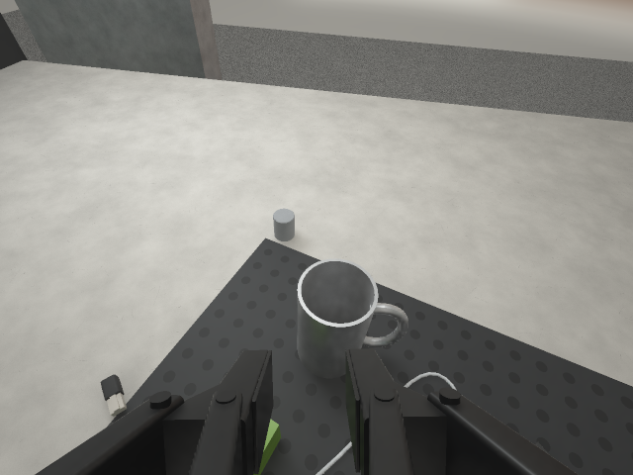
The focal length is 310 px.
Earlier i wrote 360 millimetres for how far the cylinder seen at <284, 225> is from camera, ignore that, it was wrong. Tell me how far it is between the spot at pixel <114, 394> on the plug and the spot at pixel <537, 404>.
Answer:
411 millimetres
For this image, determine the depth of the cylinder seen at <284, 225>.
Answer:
424 millimetres
